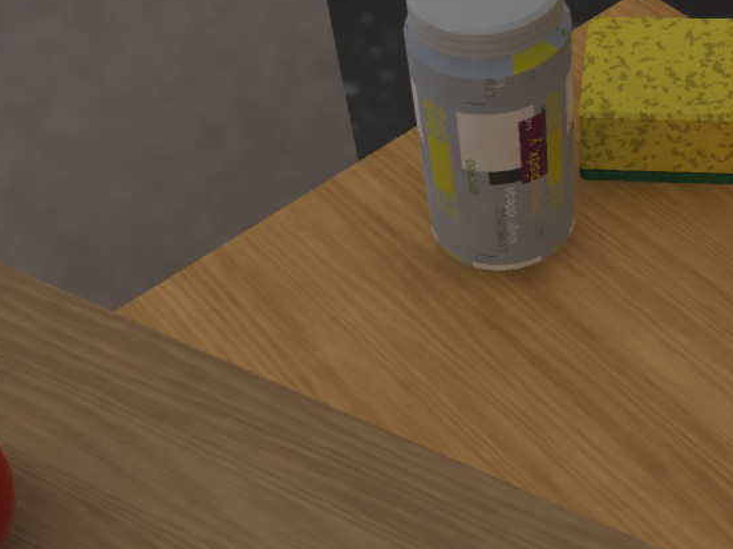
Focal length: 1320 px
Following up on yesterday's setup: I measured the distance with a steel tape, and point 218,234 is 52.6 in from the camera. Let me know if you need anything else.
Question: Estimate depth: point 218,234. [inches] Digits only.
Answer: 52.6

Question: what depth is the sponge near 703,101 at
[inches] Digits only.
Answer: 26.8

